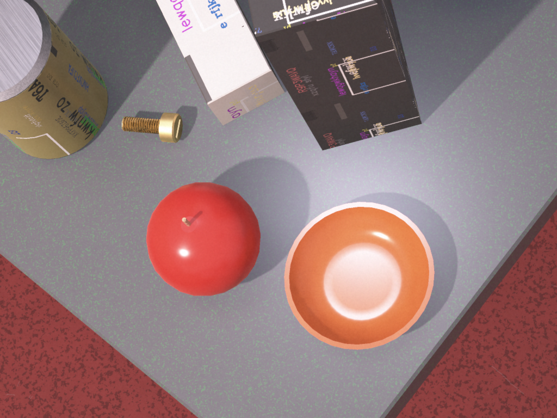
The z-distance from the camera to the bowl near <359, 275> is 34.3 inches.
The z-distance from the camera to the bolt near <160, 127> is 36 inches.
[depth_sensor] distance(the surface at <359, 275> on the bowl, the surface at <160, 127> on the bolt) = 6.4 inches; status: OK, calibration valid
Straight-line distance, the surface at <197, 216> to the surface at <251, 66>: 4.3 inches.
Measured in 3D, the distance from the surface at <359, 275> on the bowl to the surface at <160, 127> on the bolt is 6.4 inches.
